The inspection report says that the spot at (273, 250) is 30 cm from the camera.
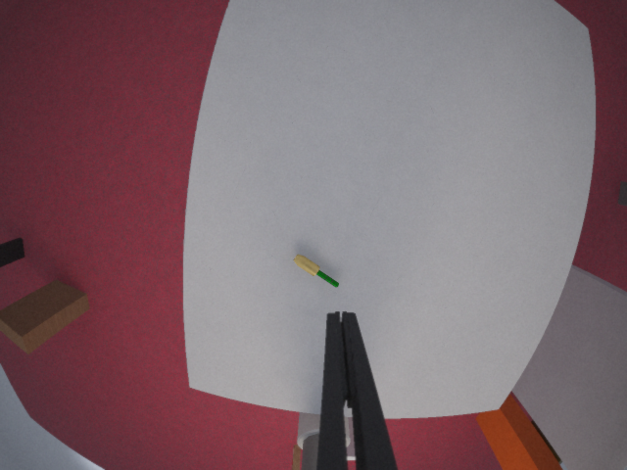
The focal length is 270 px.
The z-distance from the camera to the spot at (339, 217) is 29 cm.
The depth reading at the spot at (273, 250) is 30 cm.
